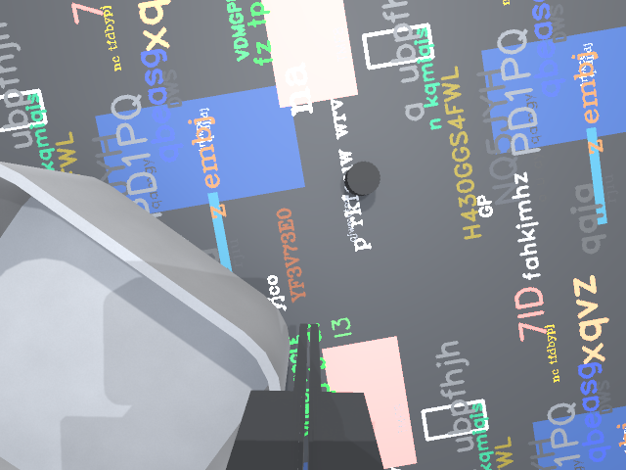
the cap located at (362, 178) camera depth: 184 millimetres
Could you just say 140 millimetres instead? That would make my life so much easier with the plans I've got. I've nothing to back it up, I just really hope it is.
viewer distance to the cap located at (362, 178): 184 millimetres
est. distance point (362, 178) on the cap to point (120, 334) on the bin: 153 millimetres
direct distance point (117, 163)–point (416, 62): 168 millimetres
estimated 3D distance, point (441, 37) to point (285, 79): 86 millimetres
